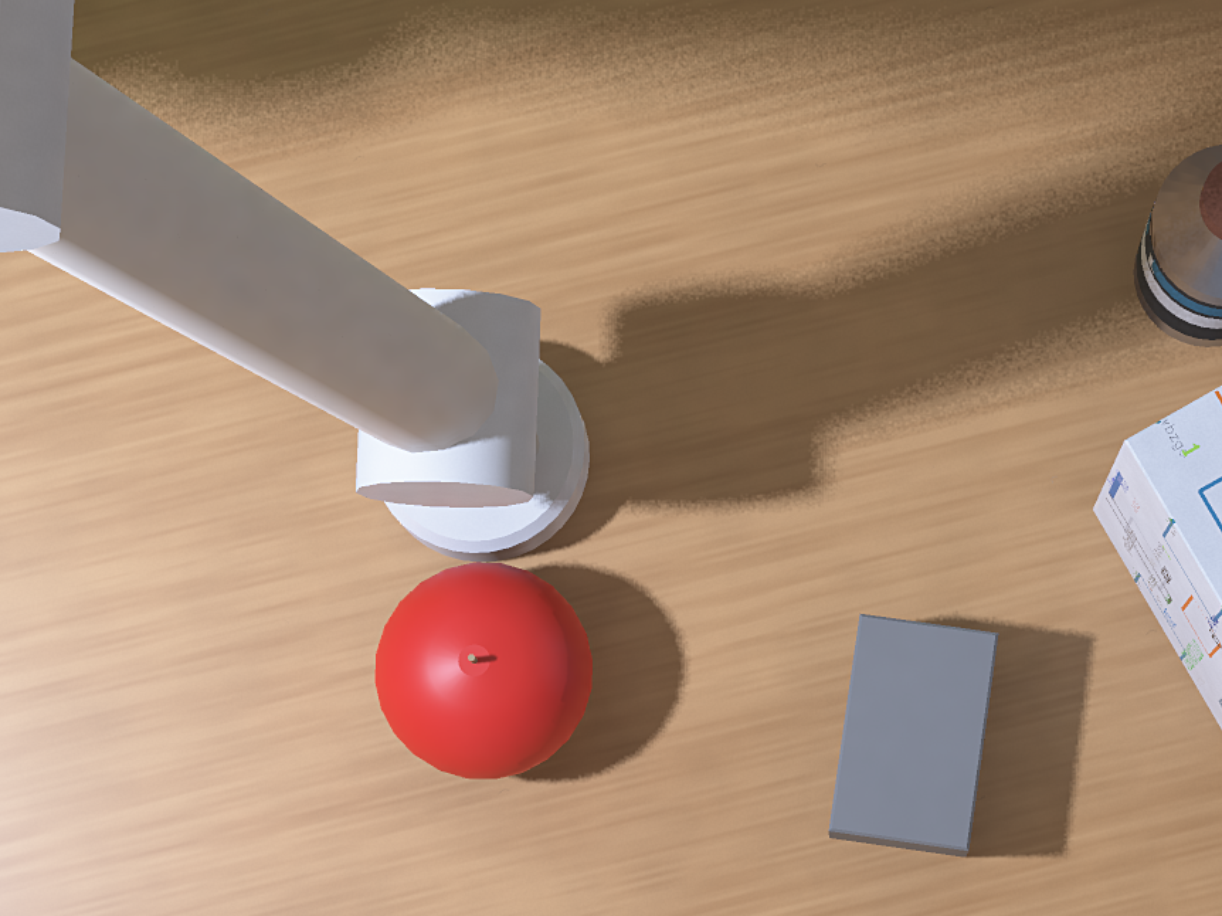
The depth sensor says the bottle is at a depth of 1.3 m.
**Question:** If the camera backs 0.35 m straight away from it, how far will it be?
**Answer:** 1.65 m

